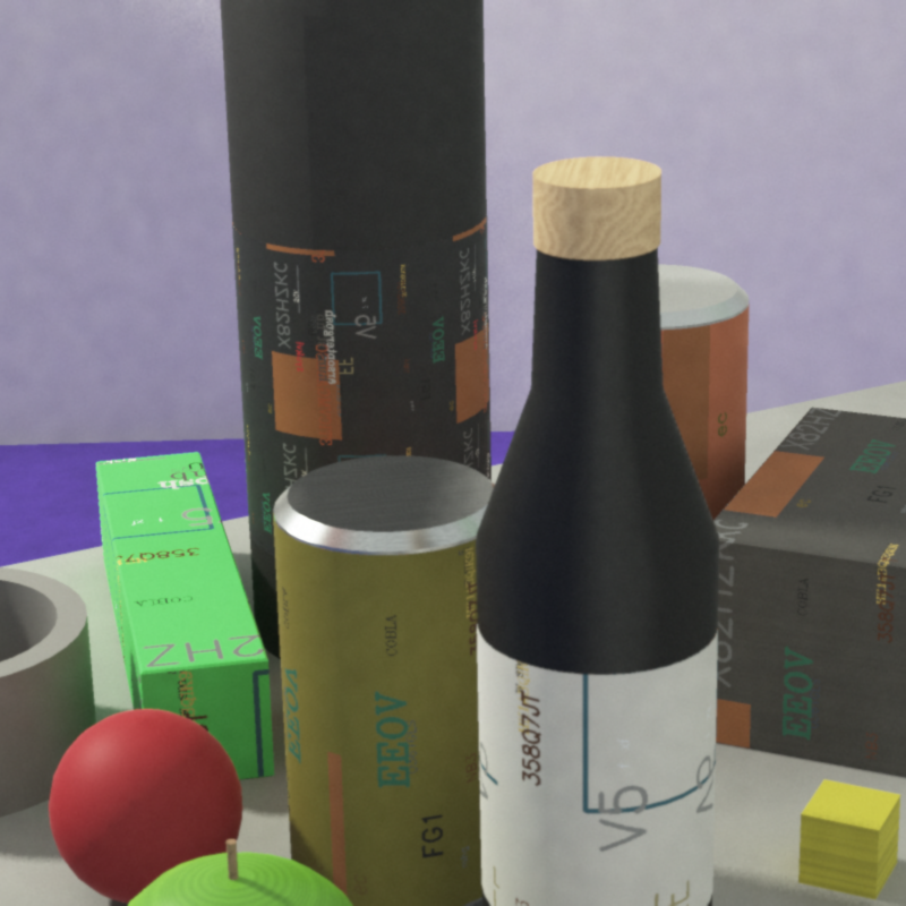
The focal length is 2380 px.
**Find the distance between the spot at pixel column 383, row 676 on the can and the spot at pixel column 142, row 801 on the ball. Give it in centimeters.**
7.8 centimetres.

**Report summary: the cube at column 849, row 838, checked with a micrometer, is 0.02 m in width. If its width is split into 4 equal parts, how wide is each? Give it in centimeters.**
0.5 centimetres.

